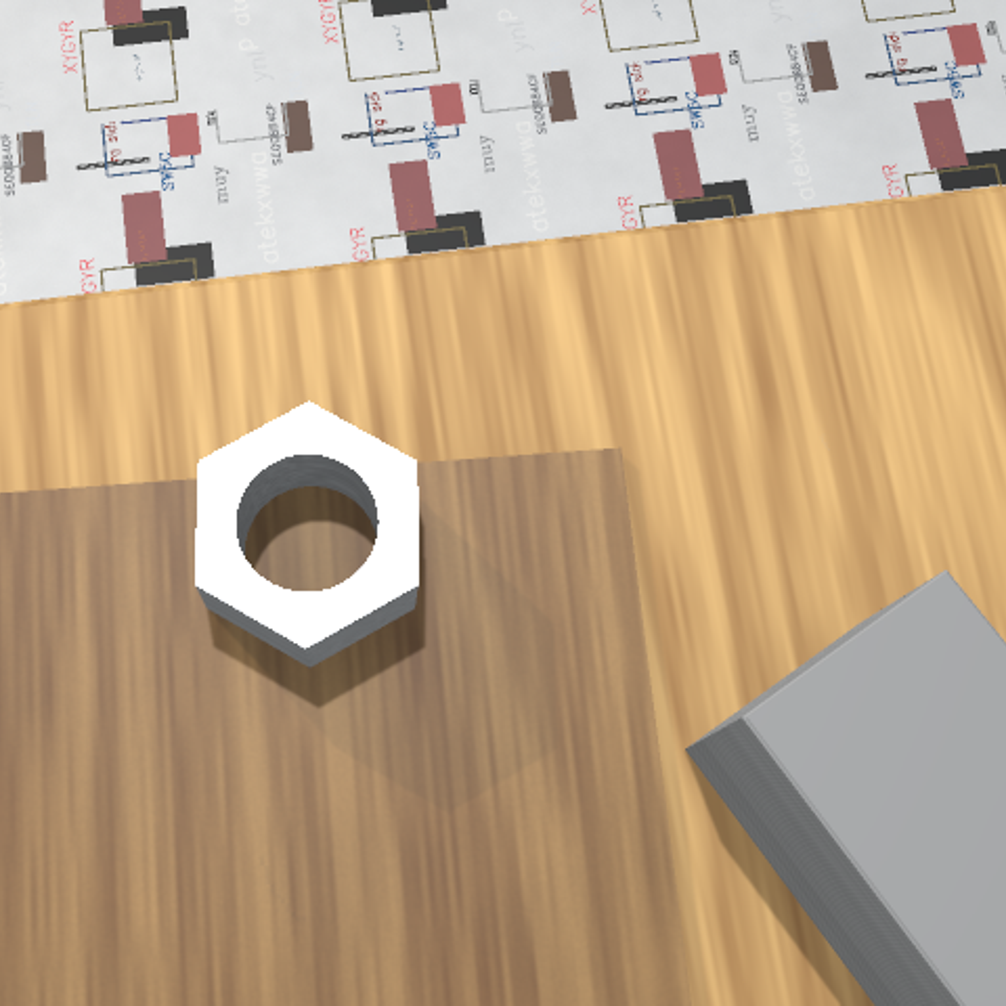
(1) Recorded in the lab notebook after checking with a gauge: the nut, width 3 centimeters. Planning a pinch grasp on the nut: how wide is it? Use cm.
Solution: 3
